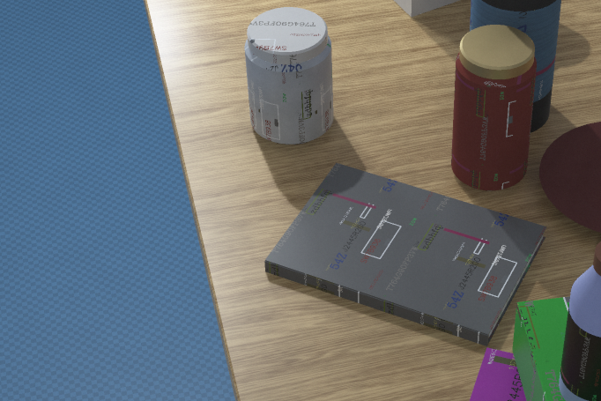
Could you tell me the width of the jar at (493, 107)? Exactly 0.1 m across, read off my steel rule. 0.1 m
